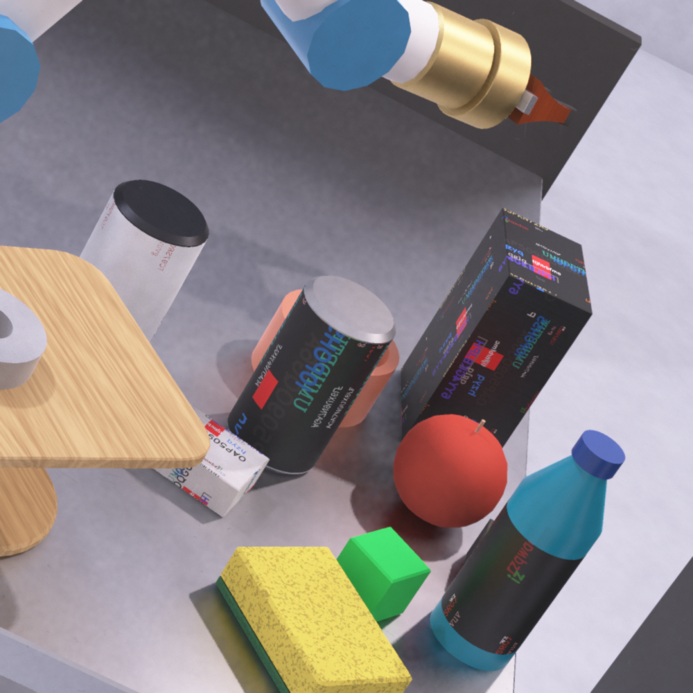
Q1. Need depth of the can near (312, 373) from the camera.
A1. The can near (312, 373) sits about 1.41 m away.

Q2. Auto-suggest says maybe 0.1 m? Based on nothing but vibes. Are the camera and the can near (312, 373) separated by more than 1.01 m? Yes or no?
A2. Yes.

